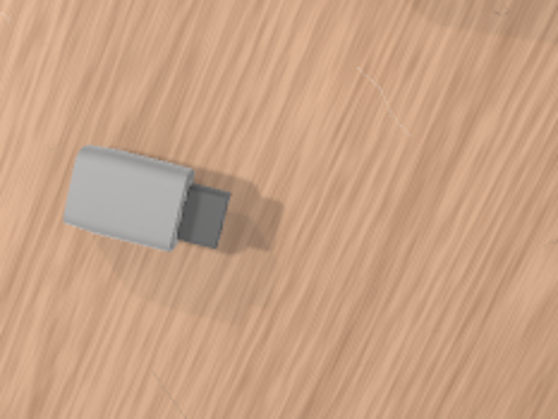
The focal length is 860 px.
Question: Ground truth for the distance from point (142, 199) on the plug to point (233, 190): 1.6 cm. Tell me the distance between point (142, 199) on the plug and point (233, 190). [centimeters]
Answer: 1.6 centimetres

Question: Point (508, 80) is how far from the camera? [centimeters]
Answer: about 13.5 centimetres

